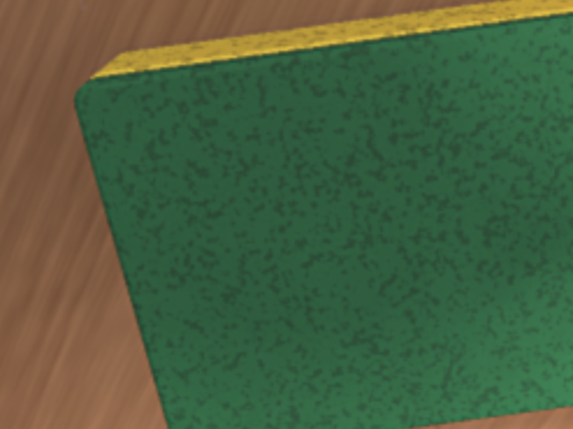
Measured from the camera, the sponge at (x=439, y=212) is 16.2 cm away.
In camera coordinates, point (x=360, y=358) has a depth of 17.3 cm.
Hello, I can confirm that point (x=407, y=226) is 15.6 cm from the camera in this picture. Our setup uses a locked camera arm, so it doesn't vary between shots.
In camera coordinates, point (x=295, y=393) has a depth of 16.9 cm.
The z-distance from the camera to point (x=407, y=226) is 15.6 cm.
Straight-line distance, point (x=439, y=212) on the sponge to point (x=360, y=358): 3 cm.
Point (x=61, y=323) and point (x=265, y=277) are 5.4 cm apart.
